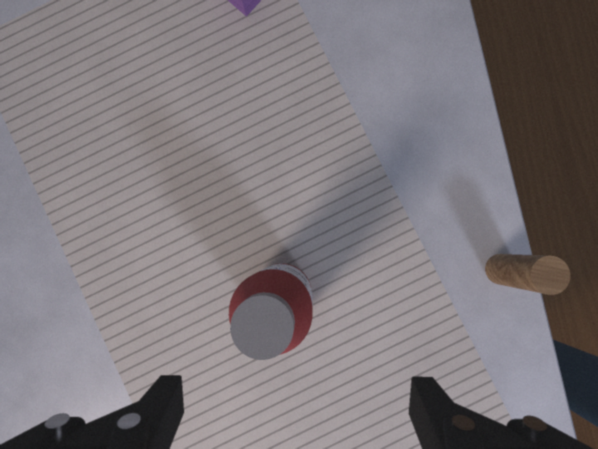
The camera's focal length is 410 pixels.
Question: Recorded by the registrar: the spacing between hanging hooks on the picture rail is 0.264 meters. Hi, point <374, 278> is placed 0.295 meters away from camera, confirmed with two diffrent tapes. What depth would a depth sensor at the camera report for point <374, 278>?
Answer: 0.295 meters

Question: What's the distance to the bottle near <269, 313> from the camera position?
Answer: 0.172 meters

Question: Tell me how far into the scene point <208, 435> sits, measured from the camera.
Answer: 0.292 meters

